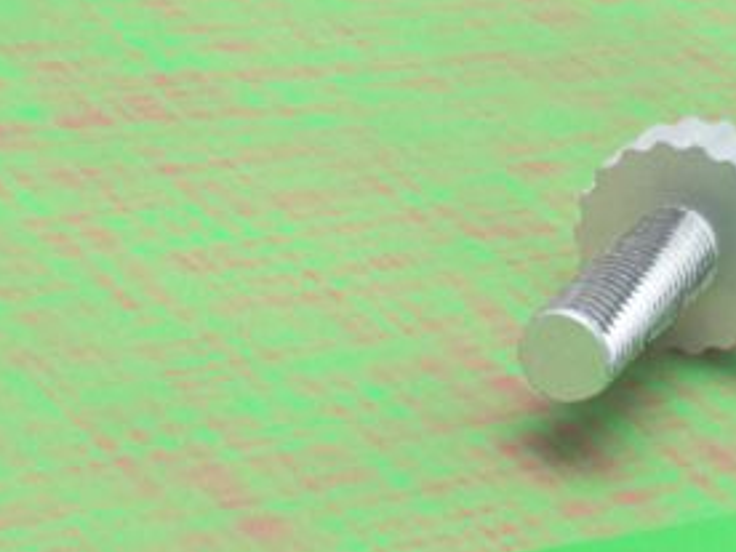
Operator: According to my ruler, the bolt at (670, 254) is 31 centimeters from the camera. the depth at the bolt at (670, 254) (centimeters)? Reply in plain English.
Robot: The camera depth at the bolt at (670, 254) is 31 centimeters.
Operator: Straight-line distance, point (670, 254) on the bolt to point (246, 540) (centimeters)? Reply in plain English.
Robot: Point (670, 254) on the bolt and point (246, 540) are 6 centimeters apart.
